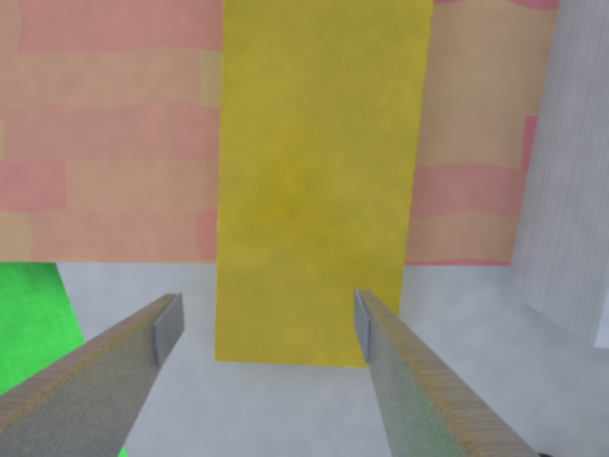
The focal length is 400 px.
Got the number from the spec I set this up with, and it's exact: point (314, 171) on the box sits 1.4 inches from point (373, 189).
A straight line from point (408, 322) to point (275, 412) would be 4.5 inches long.
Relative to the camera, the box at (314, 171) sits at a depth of 9 inches.
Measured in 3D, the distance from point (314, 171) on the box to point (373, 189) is 1.4 inches.
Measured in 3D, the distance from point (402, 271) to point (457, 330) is 2.9 inches.
